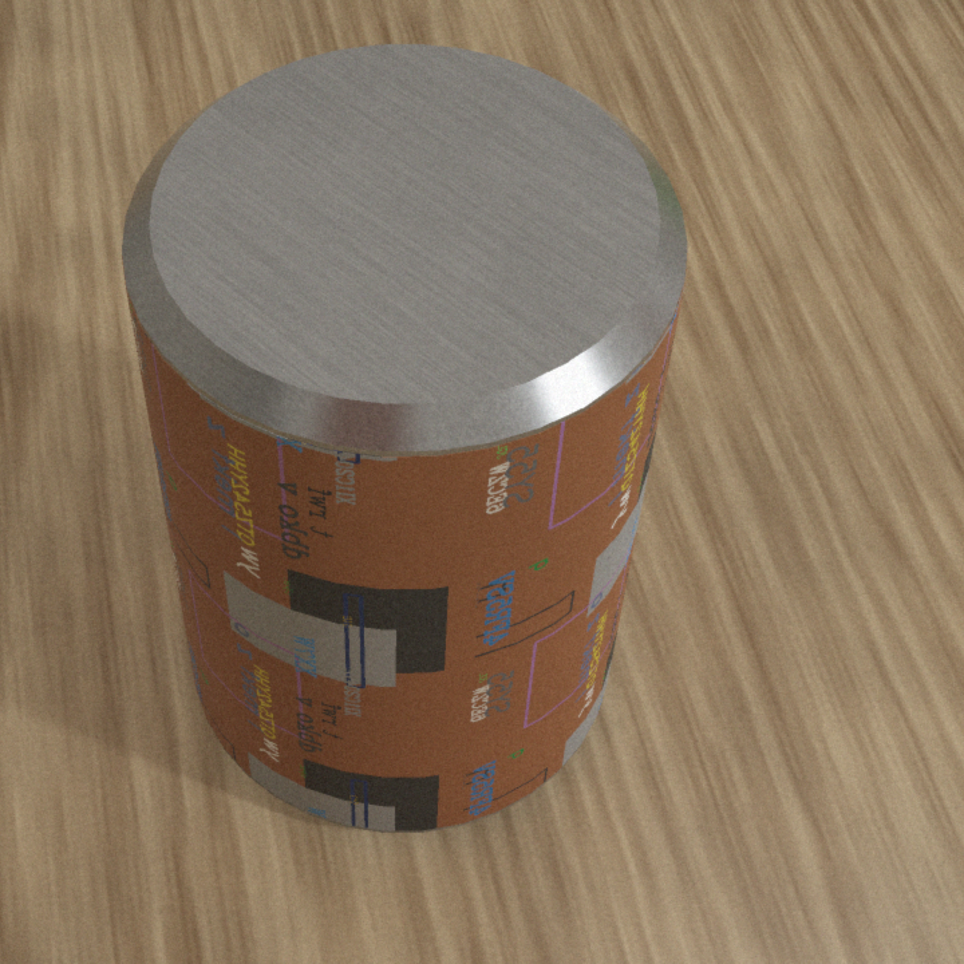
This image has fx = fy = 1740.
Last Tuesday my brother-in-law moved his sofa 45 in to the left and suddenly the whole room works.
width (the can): 2.7 in
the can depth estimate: 8.1 in
